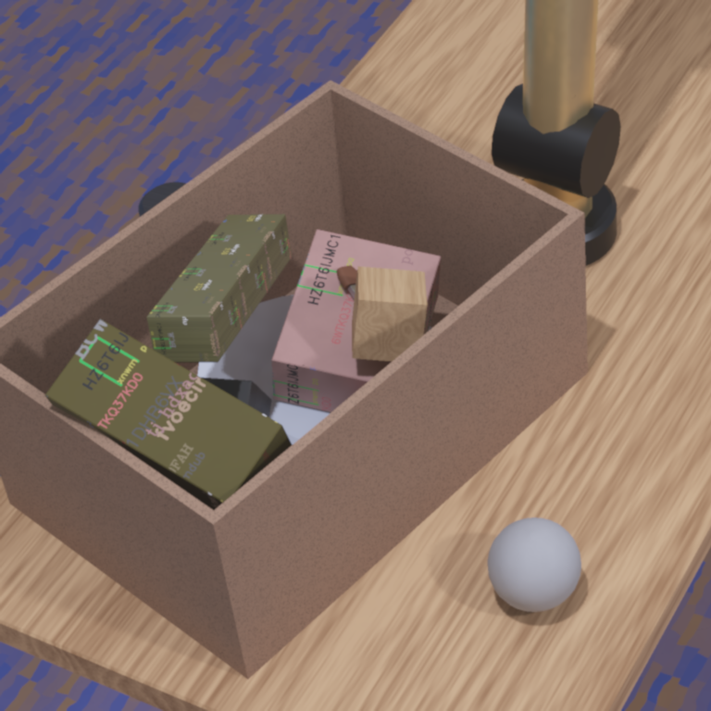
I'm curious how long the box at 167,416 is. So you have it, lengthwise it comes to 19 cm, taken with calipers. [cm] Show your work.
Physical span = 19.0 cm (given)
Answer: 19.0 cm
